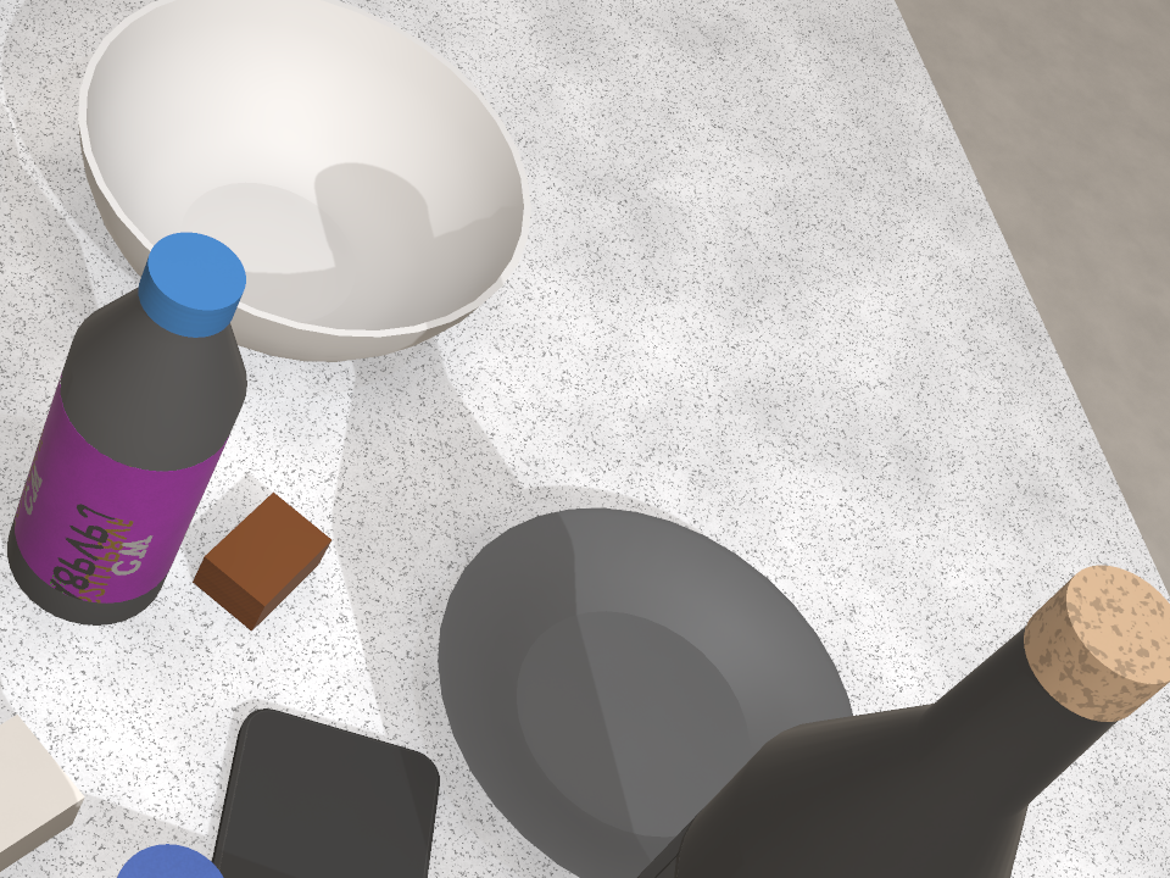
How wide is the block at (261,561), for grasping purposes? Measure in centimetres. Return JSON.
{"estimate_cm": 3.1}

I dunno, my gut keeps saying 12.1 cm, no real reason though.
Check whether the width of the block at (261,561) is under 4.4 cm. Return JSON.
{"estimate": true}

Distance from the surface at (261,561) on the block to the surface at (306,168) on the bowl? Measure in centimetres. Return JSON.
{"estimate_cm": 20.9}

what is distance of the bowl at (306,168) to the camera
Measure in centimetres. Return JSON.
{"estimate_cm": 88.4}

